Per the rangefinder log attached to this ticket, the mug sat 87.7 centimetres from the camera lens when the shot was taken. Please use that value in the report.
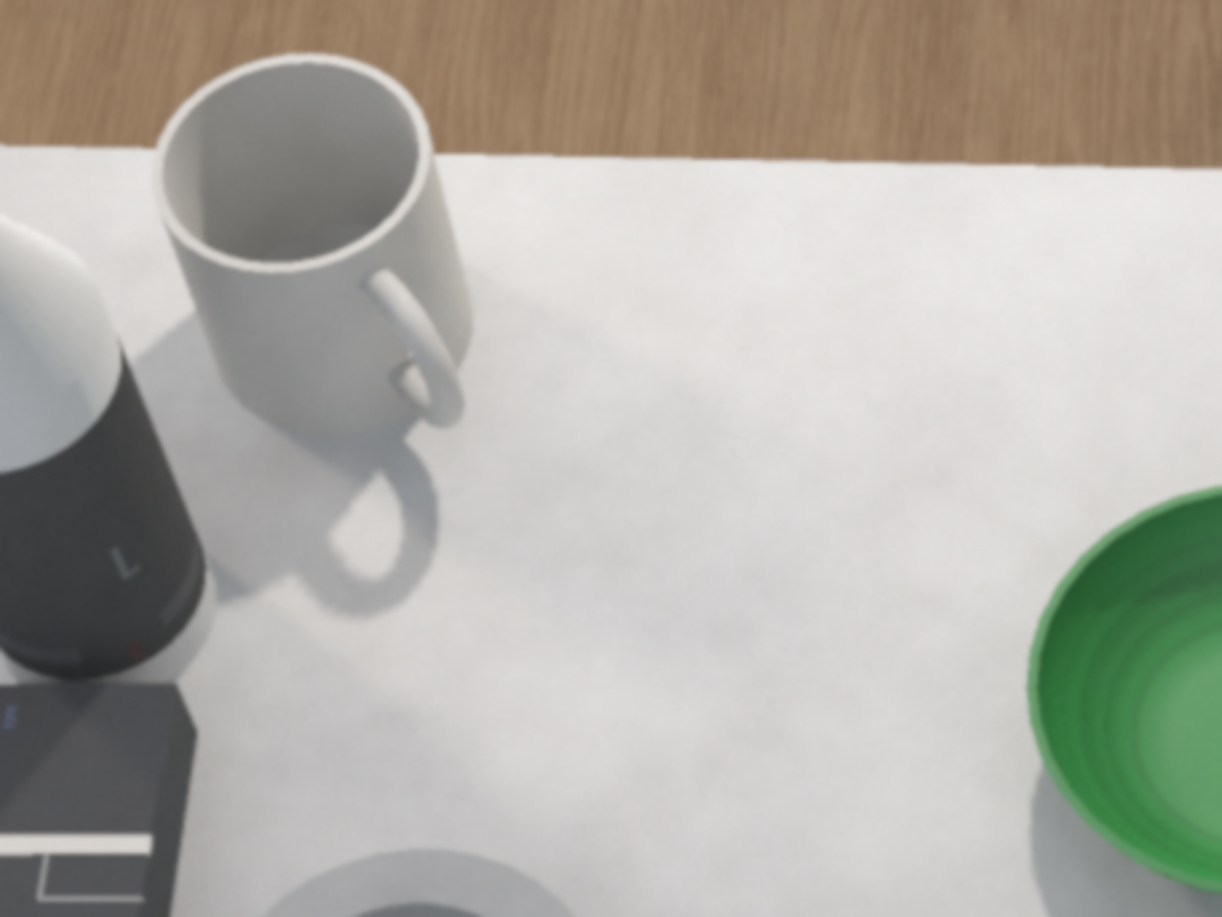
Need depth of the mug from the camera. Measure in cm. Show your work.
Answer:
Depth = 87.7 cm, as given
No estimate is needed, so the answer is 87.7 cm.
